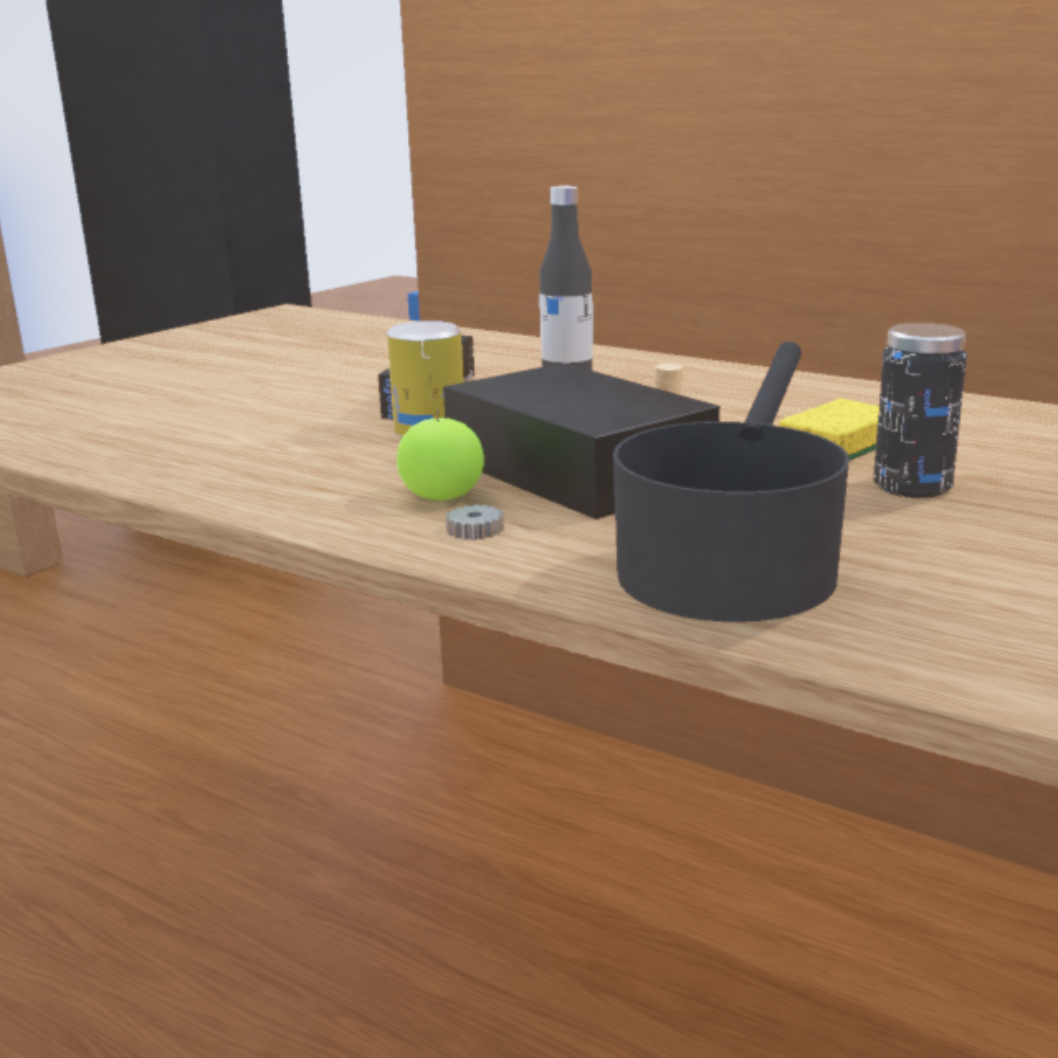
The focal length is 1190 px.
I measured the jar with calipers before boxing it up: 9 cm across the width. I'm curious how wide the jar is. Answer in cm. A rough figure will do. 9 cm
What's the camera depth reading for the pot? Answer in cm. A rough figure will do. About 104 cm
